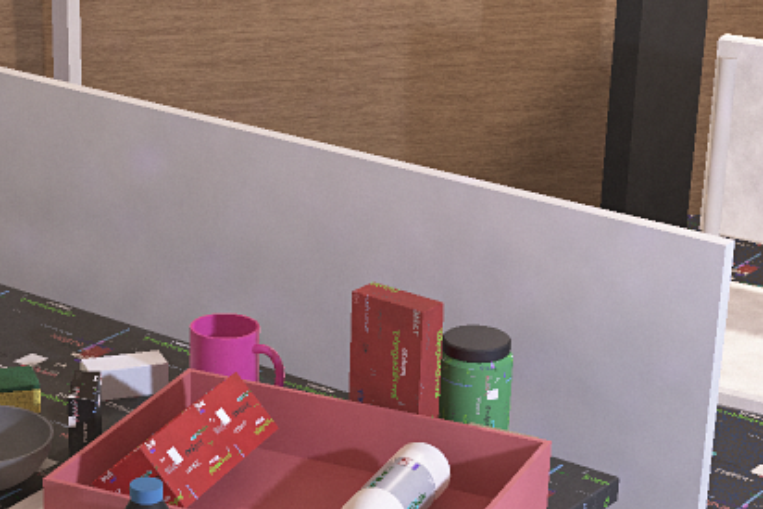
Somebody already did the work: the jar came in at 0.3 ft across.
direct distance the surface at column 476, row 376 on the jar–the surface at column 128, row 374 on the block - 1.7 ft
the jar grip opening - 0.3 ft
